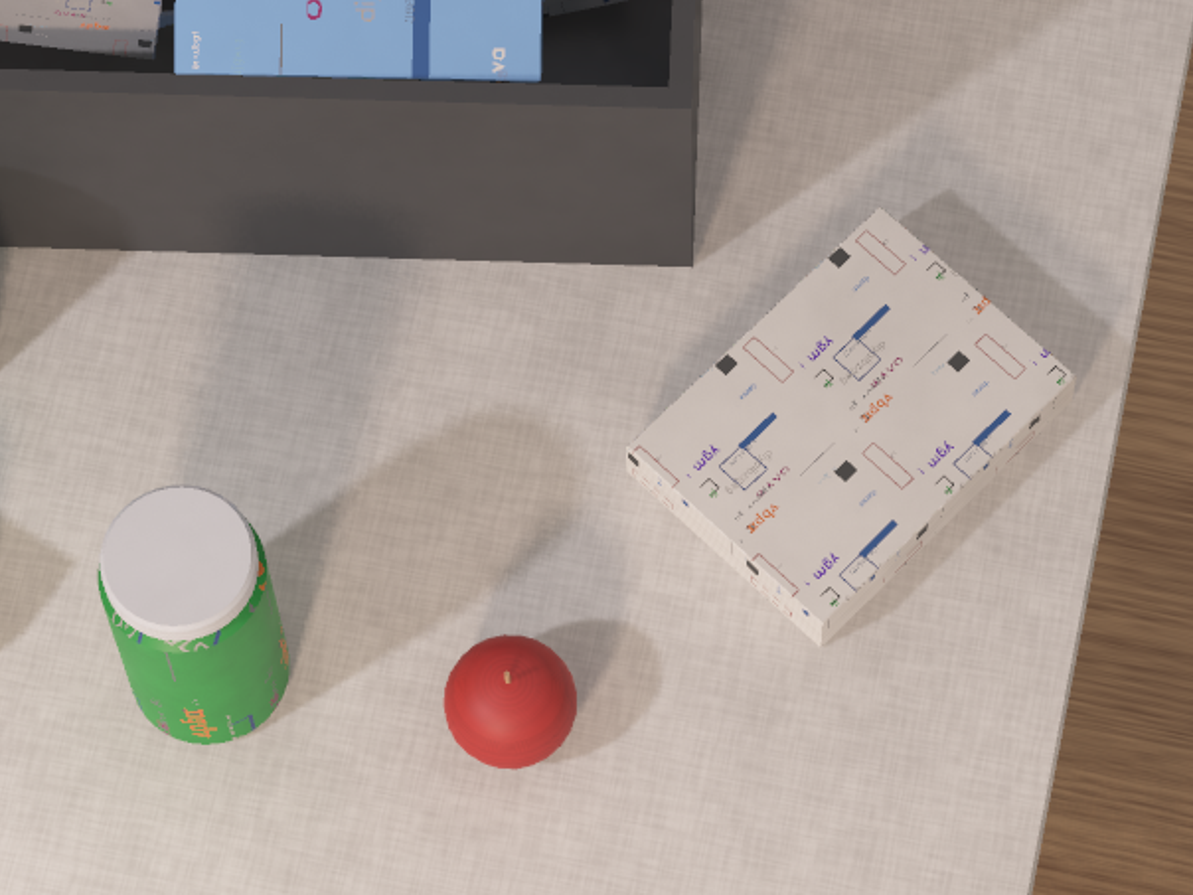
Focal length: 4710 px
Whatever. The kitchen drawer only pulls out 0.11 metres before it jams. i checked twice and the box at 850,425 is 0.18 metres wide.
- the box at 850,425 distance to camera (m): 2.22
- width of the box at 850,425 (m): 0.18
